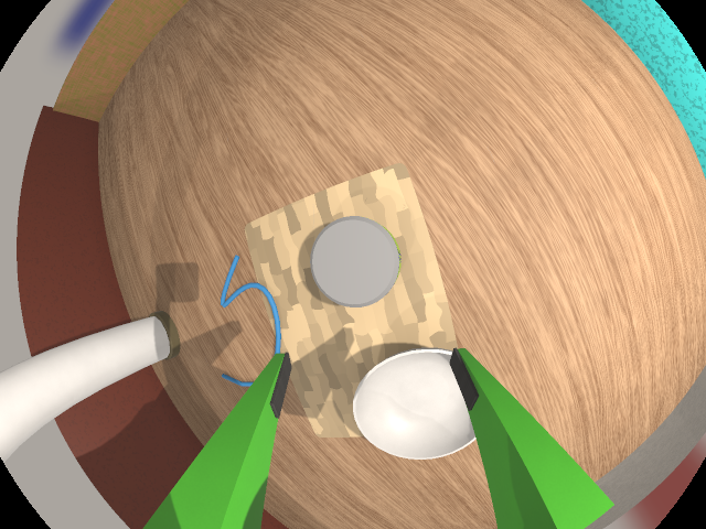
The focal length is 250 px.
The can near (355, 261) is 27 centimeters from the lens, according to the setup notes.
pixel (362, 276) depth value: 27 centimeters
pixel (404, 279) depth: 30 centimeters
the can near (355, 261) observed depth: 27 centimeters
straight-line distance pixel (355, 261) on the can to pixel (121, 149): 82 centimeters
